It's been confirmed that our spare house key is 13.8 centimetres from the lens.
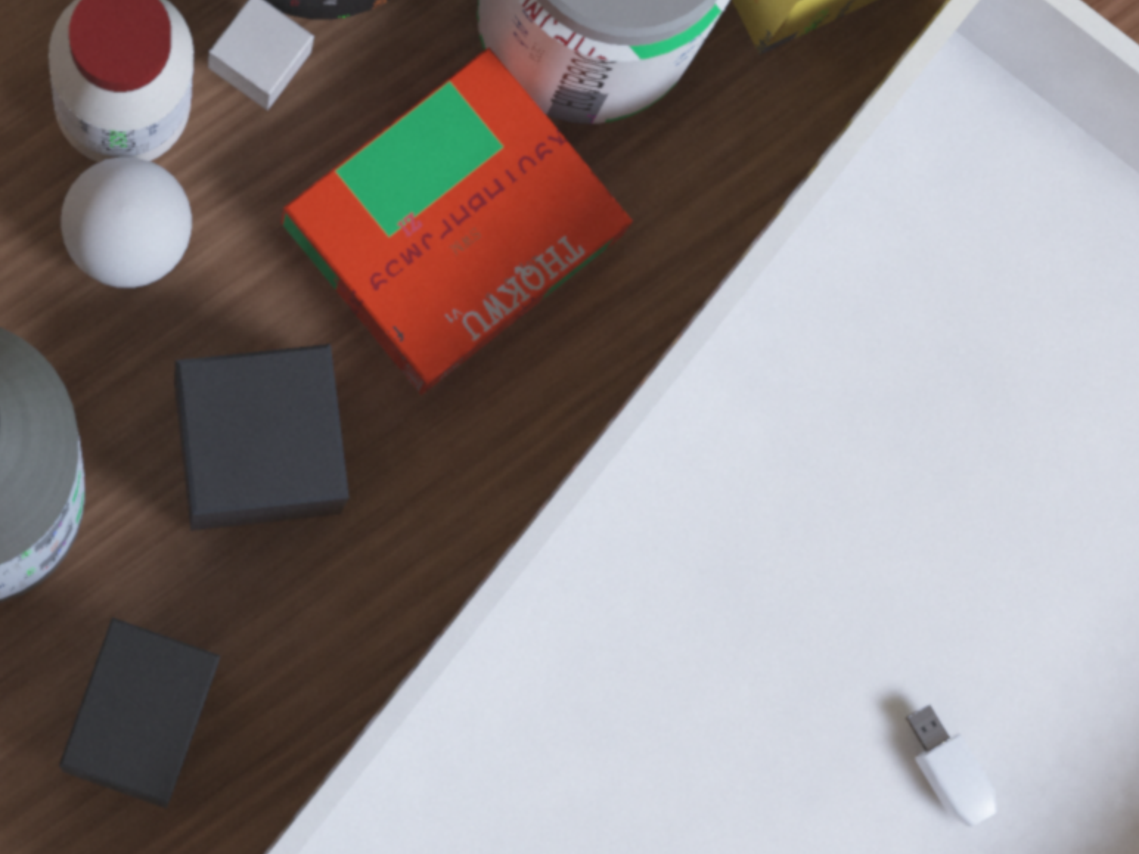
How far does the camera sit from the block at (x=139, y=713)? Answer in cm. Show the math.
True size ~ 3.4 cm
Edge pixels: (84, 693), (194, 732)
Size in the image = sqrt((194 - 84)**2 + (732 - 693)**2) = 117 px
Focal length ~ 3670 px
Depth = focal length * true size / size in the image = 3670 * 3.4 / 117 = 106.6 cm
